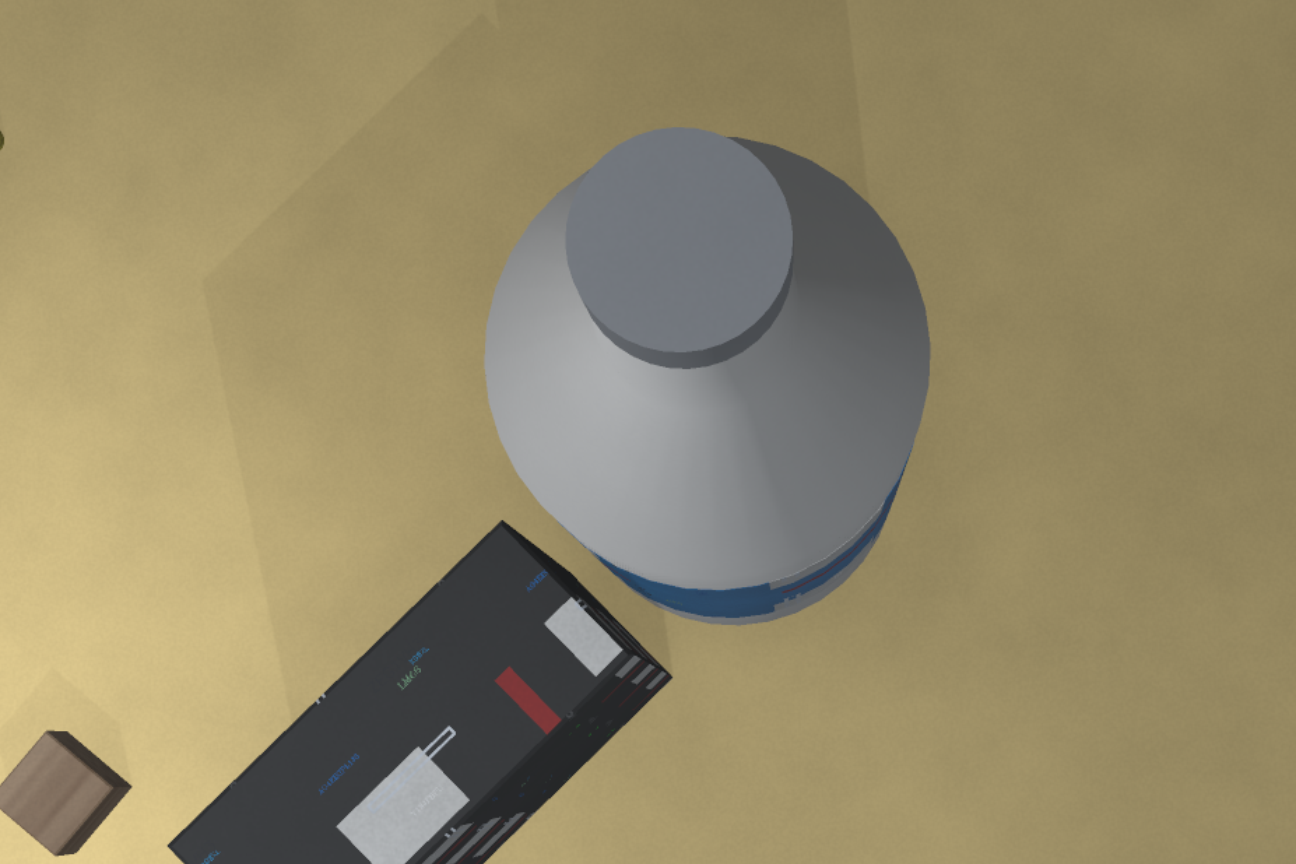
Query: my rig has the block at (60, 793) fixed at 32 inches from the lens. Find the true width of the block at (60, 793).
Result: 1.1 inches
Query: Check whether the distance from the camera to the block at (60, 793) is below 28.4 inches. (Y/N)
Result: N
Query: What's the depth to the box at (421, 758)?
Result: 25.4 inches
